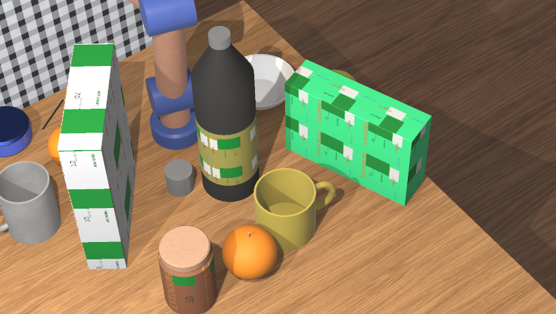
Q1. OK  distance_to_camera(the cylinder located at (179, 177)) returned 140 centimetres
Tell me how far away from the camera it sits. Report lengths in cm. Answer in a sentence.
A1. The scene depth at the cylinder located at (179, 177) is 140 cm.

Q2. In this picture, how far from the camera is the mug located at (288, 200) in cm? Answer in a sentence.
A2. The distance from the camera to the mug located at (288, 200) is 141 cm.

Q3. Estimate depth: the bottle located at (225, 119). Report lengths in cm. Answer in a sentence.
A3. The distance between the lens and the bottle located at (225, 119) is 130 cm.

